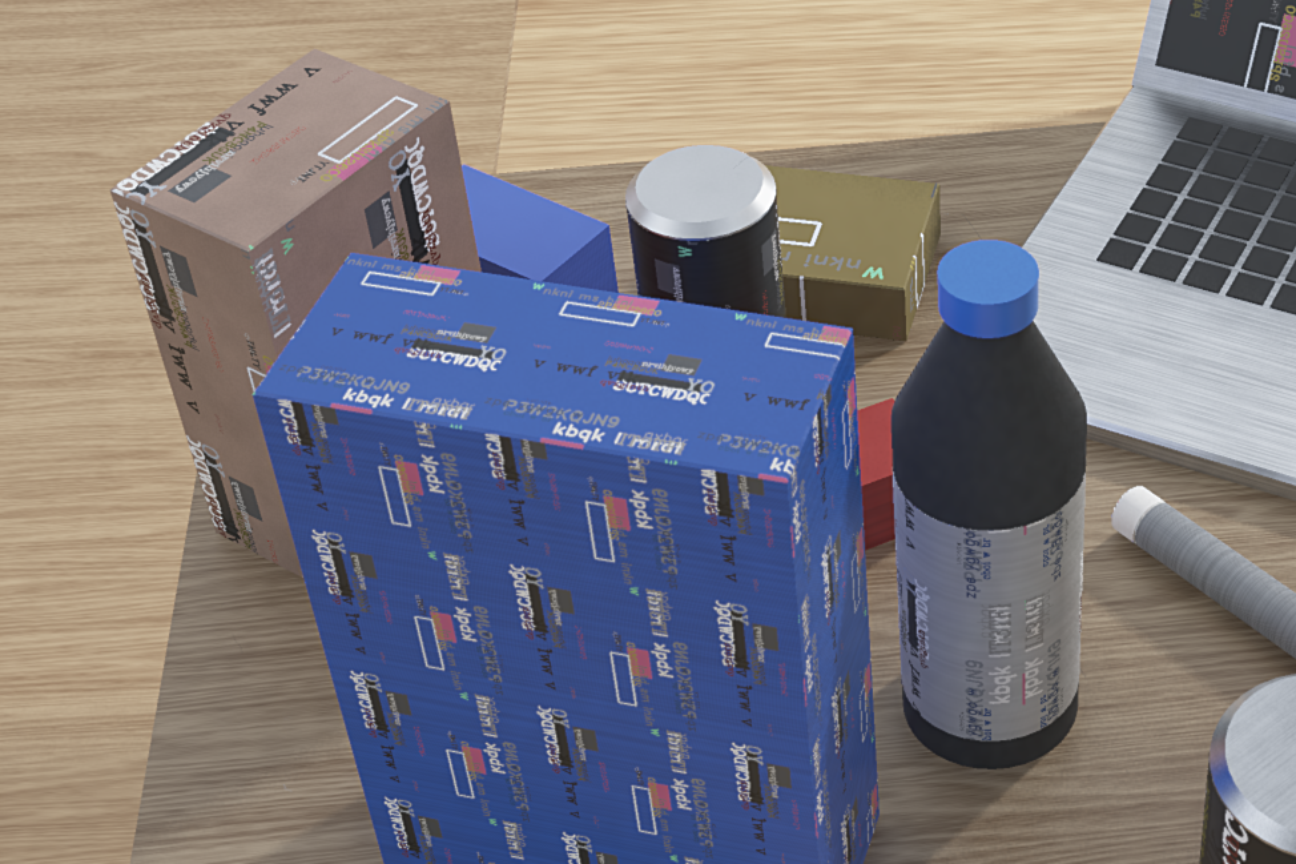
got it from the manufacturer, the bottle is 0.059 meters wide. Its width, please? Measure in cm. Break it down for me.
Actual size ≈ 5.9 cm (from the question)
So the width is 5.9 cm.
